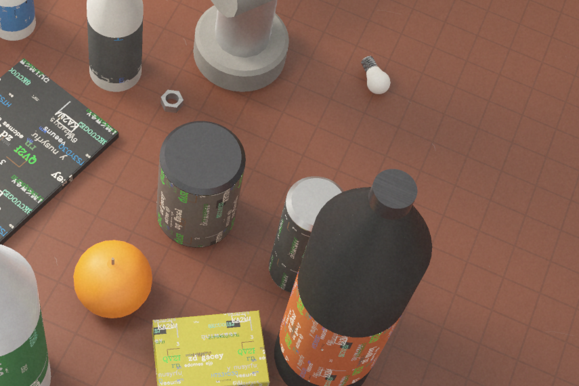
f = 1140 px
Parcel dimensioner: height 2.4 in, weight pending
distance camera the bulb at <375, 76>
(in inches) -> Close to 45.3 in.
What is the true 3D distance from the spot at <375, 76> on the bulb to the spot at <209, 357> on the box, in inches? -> 13.6 in
